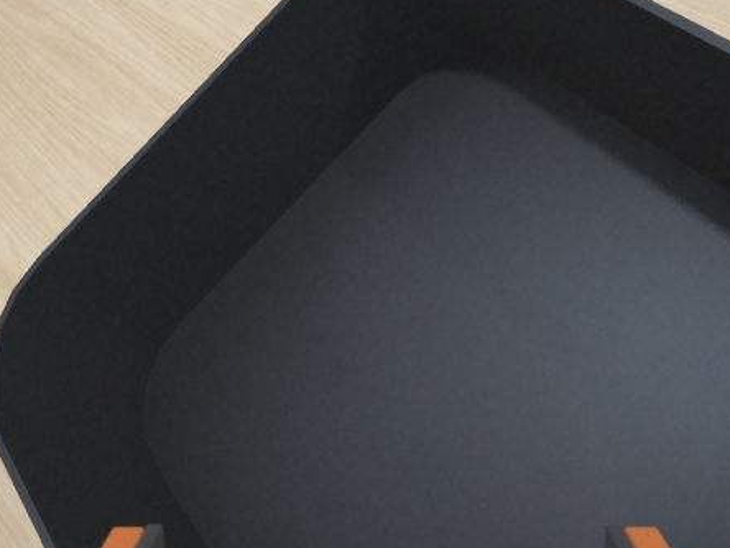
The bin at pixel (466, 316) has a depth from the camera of 10.8 inches.
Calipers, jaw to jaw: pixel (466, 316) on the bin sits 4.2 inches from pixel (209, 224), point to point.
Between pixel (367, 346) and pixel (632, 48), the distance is 5.5 inches.
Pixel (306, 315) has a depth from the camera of 11.8 inches.
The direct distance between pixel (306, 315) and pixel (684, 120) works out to 6.1 inches.
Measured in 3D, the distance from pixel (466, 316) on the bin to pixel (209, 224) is 4.2 inches.
